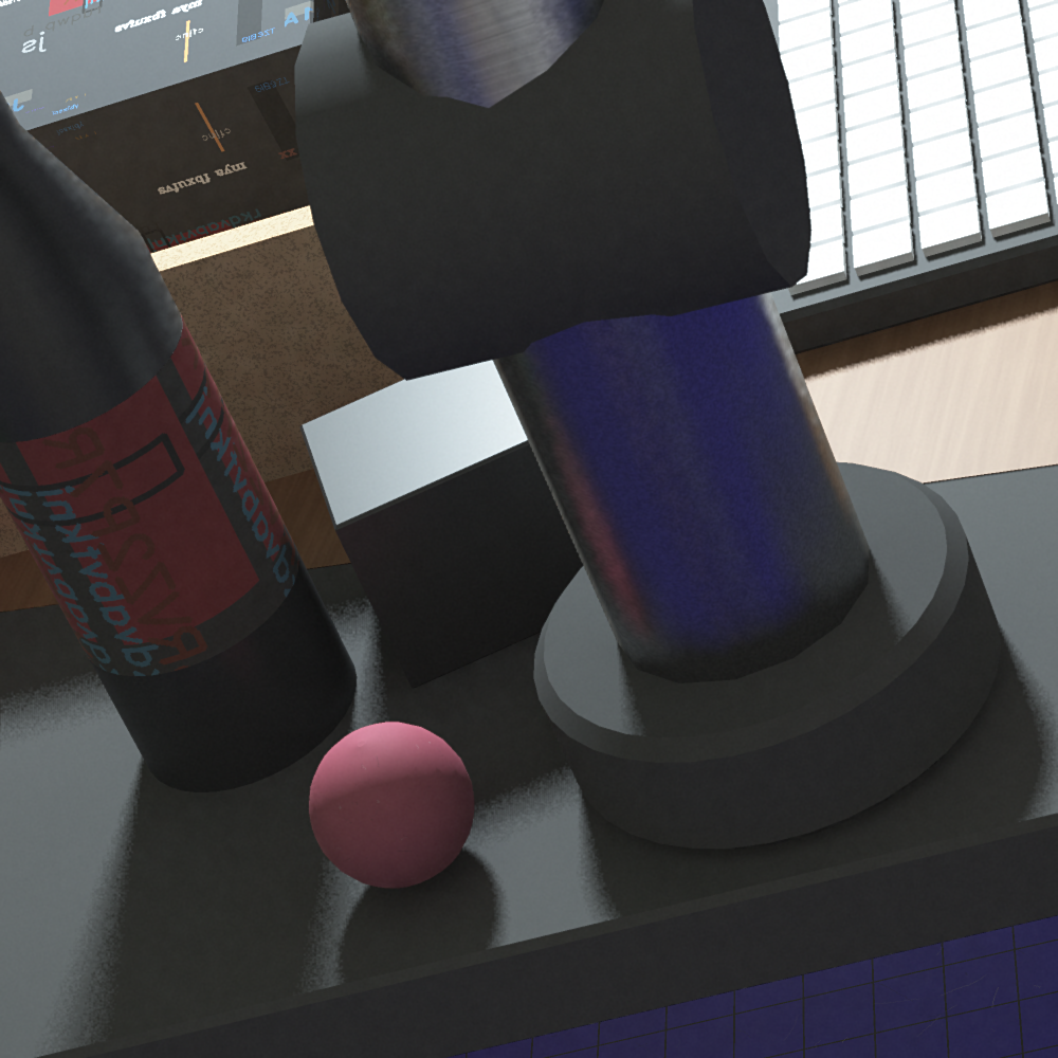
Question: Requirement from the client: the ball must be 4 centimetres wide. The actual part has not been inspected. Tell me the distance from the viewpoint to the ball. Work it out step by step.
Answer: True size: about 3.9 cm
Edges: (318, 768), (464, 841)
Apparent size = sqrt((464 - 318)^2 + (841 - 768)^2) = 163 px
Focal length: about 3720 px
Depth = focal length * true size / apparent size = 3720 * 3.9 / 163 = 89.0 cm
